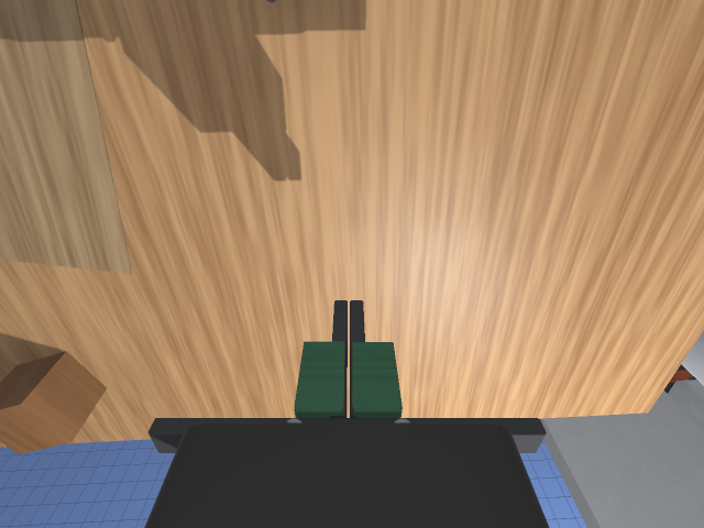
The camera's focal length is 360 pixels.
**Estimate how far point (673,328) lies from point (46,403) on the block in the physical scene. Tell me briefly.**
Just about 18 inches.

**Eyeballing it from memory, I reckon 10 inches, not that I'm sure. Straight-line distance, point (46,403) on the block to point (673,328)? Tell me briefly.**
Around 18 inches, point to point.

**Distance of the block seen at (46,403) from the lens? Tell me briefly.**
Maybe 10 inches.

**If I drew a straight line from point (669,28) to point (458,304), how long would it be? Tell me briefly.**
Just about 7 inches.

